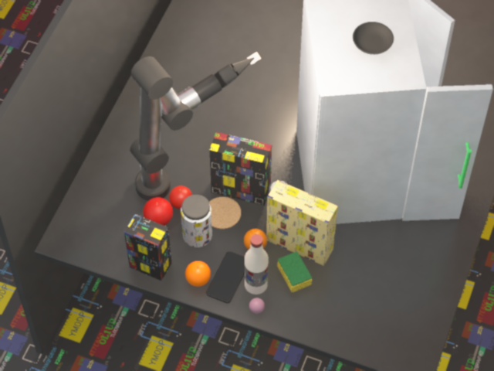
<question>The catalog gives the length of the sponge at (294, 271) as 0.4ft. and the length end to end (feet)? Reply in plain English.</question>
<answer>The true length of the sponge at (294, 271), not its pixel size, is 0.4ft.</answer>
